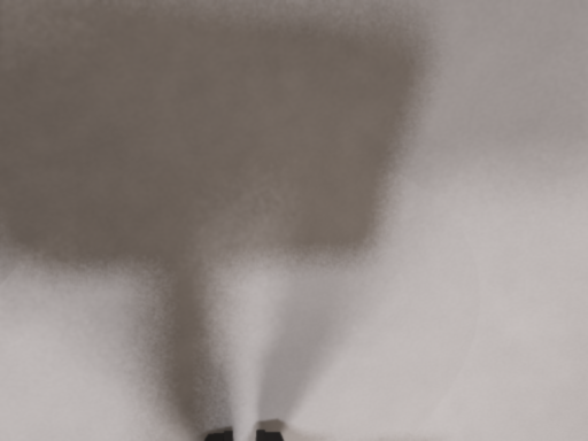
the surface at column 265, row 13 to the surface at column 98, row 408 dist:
9 centimeters
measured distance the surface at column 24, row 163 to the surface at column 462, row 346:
11 centimeters
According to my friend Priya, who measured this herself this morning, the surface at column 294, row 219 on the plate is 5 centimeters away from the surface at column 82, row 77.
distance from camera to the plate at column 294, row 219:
10 centimeters
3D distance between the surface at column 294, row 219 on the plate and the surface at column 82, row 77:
5 centimeters
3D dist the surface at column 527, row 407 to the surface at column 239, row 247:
11 centimeters
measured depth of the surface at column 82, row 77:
7 centimeters
